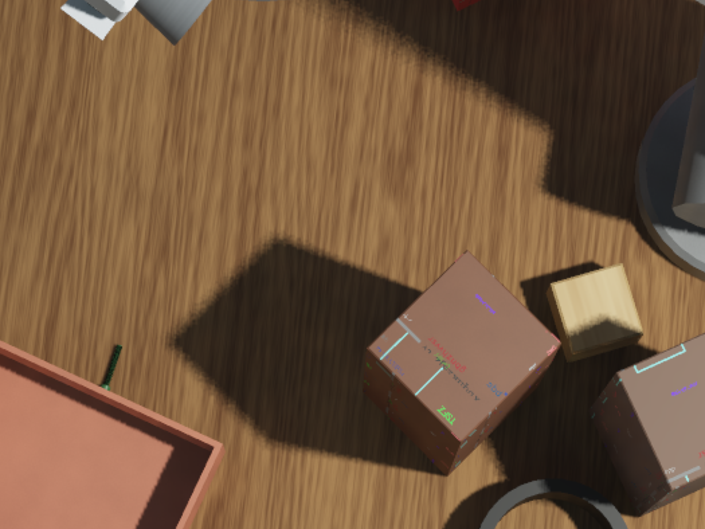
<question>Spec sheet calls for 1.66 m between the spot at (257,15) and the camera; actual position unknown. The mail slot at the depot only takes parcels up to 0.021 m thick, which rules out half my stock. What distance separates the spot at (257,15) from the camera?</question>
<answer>2.02 m</answer>
